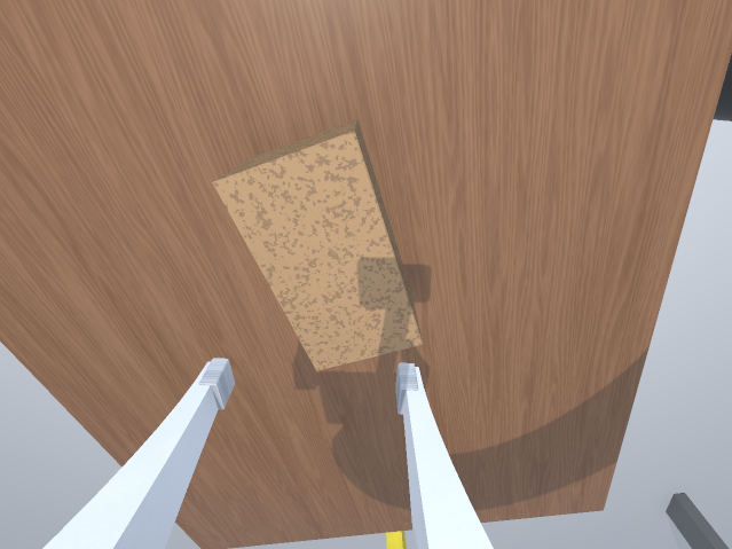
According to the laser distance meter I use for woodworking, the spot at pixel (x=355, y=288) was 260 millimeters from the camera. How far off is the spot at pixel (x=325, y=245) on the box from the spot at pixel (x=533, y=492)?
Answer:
~607 millimeters
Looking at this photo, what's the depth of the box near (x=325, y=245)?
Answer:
~242 millimeters
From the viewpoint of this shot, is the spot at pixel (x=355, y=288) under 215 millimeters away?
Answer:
no
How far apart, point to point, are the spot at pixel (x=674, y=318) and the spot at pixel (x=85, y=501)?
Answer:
~3645 millimeters
